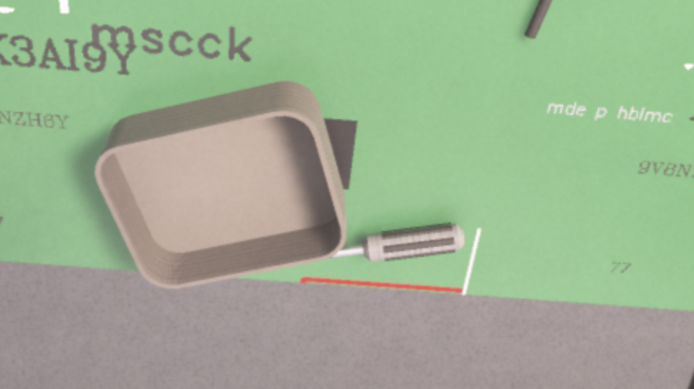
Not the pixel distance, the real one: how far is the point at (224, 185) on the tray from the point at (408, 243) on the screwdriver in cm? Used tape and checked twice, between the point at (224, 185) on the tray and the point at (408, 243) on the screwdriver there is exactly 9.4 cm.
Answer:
9.4 cm
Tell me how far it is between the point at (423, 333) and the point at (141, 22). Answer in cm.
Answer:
108.3 cm
